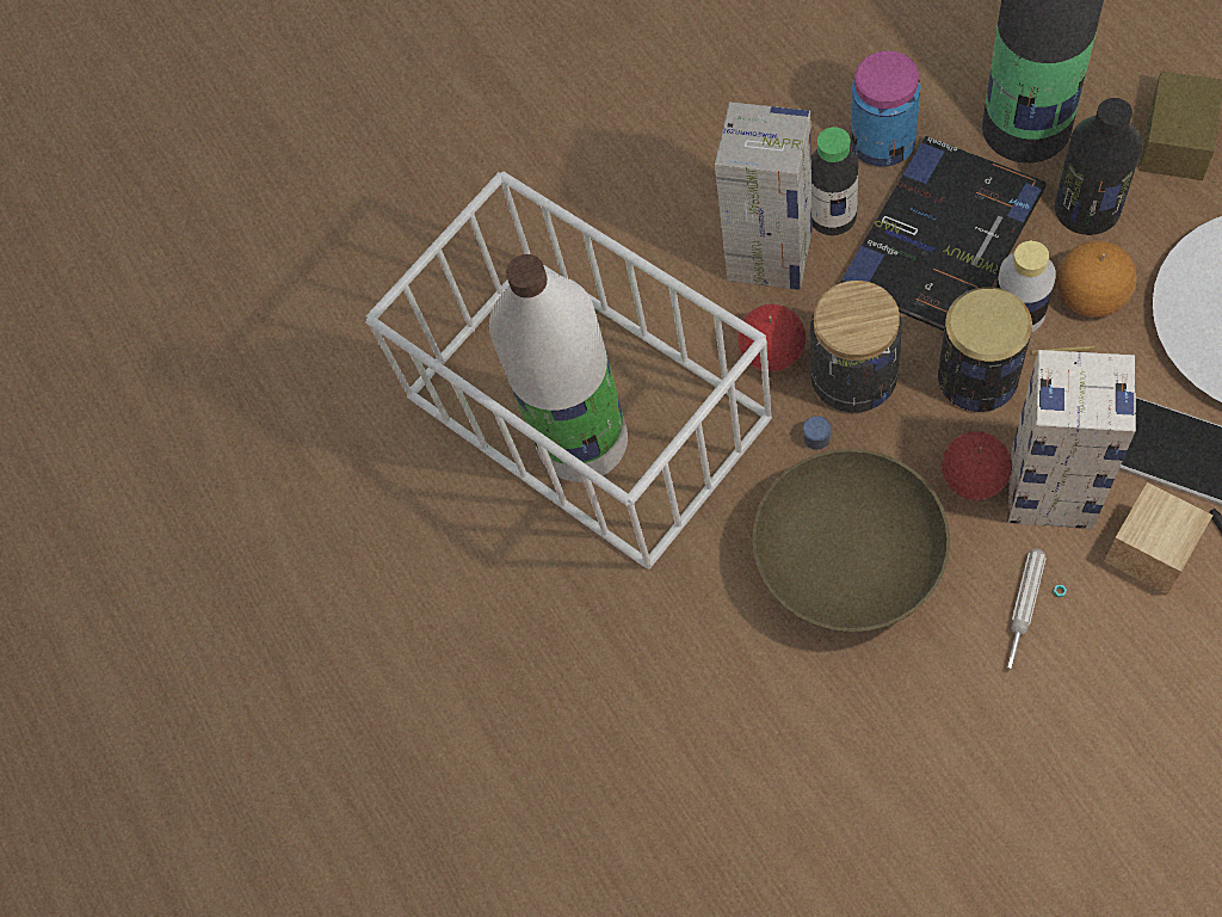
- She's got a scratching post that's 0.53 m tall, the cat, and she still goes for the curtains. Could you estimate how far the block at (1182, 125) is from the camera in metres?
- About 1.47 m
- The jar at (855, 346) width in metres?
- About 0.08 m
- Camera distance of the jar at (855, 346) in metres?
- About 1.34 m
